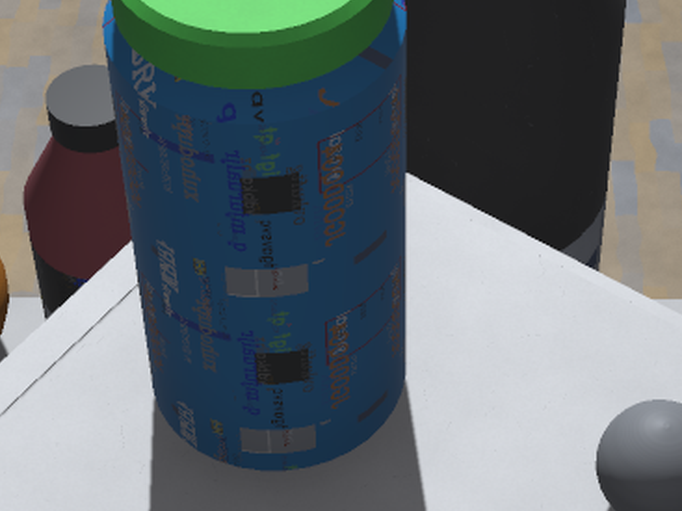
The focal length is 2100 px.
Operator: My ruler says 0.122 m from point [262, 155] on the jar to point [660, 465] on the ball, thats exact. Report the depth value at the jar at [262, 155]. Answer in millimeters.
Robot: 417
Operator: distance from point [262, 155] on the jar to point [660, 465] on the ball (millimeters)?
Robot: 122
